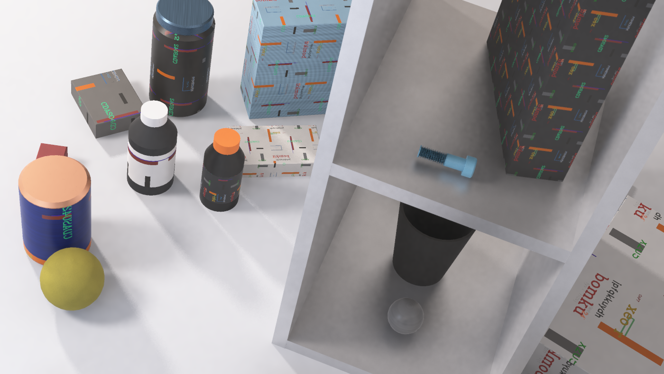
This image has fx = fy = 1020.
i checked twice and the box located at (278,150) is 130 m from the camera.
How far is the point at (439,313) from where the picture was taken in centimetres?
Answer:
115.4 cm
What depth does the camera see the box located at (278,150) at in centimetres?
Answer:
About 126.6 cm, going by the photo. Is 130 m a typo?
